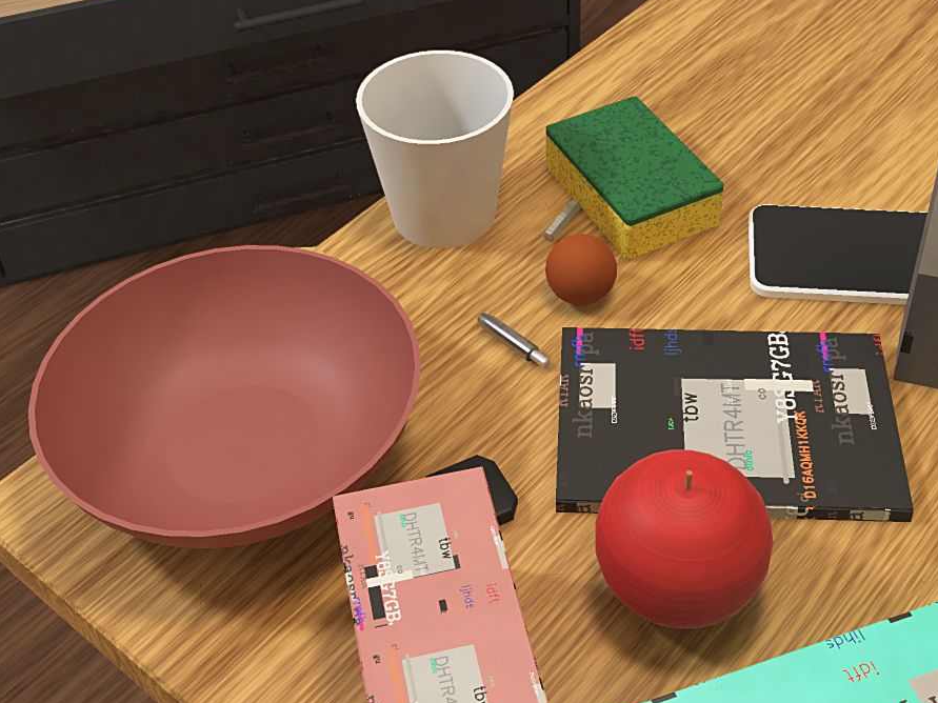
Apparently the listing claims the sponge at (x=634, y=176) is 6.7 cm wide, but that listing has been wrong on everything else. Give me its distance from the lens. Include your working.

True size ≈ 7.3 cm
Edges: (587, 214), (677, 136)
Apparent size = √((677 − 587)² + (214 − 136)²) = 119 px
Focal length ≈ 1390 px
Depth = focal length × true size ÷ apparent size = 1390 × 7.3 ÷ 119 = 85.3 cm
